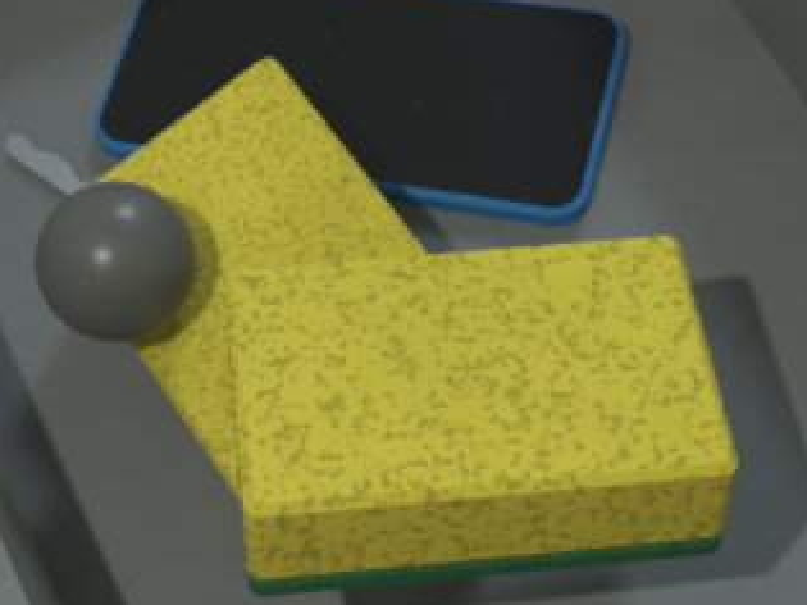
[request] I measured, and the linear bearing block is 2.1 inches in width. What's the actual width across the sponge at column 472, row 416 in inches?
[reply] 2.9
